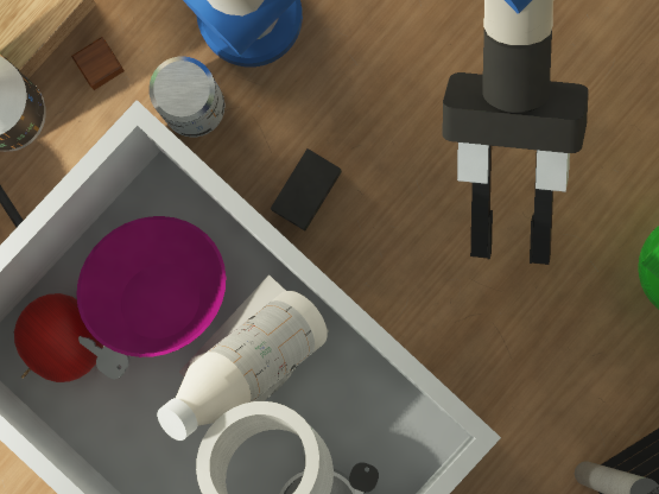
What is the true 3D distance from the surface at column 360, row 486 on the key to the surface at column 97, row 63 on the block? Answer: The segment joining the surface at column 360, row 486 on the key and the surface at column 97, row 63 on the block has a length of 0.42 m.
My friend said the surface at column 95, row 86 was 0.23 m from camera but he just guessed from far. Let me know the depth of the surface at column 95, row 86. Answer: In camera coordinates, the surface at column 95, row 86 has a depth of 2.42 m.
